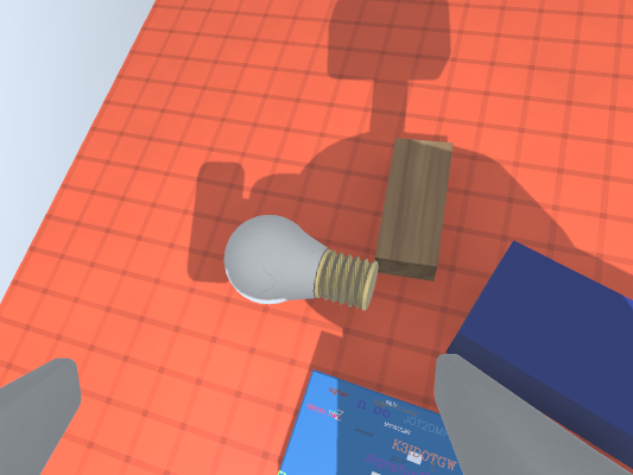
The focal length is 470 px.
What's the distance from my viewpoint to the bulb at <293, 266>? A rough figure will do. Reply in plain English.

Approximately 22 cm.

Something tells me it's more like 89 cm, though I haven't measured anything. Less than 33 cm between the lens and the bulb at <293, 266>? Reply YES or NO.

YES

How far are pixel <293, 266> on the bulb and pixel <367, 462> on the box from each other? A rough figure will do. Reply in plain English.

Around 9 cm, point to point.

